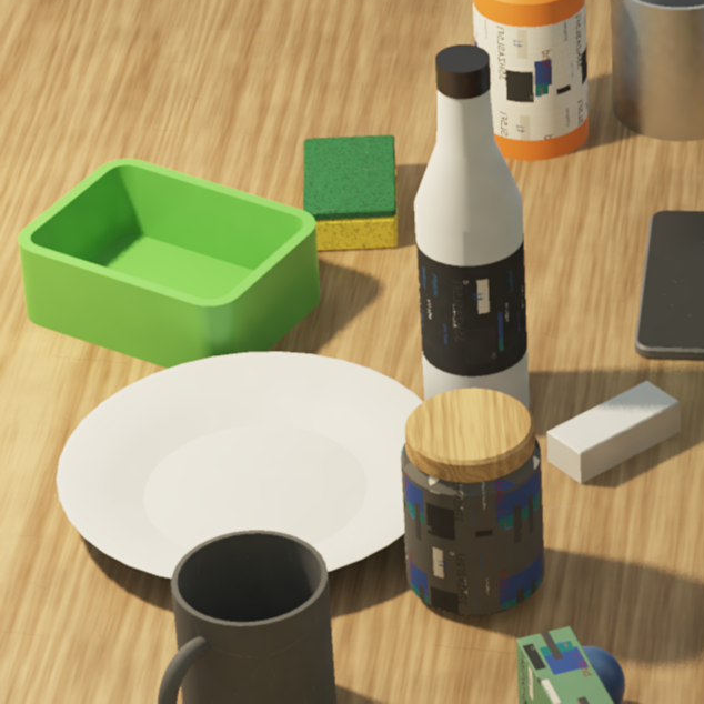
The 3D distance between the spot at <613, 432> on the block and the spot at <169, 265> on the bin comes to 34 centimetres.
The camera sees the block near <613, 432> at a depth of 238 centimetres.
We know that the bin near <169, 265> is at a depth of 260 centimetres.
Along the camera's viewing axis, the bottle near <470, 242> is 238 centimetres out.
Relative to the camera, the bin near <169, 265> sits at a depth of 260 centimetres.
